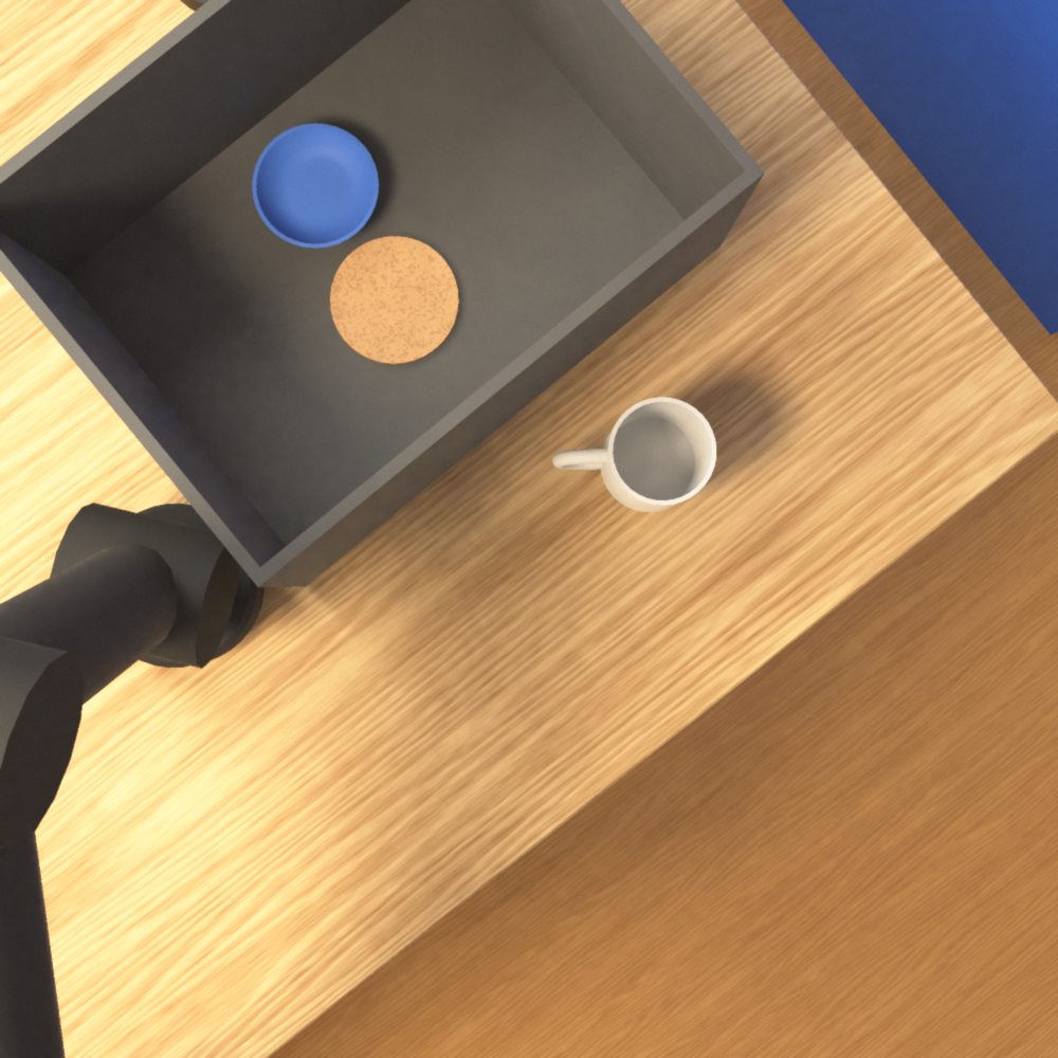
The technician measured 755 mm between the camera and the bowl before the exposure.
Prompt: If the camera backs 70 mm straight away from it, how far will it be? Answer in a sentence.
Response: Going by the figure you gave, it's 825 mm.

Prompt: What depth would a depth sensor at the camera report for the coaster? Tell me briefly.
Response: 752 mm.

